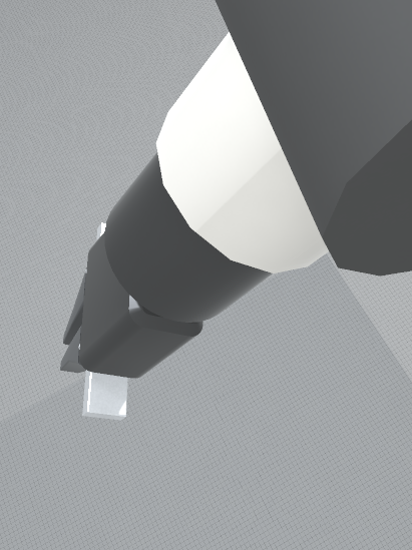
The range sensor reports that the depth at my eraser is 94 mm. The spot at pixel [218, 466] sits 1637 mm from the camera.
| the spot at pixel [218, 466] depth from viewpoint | 1637 mm |
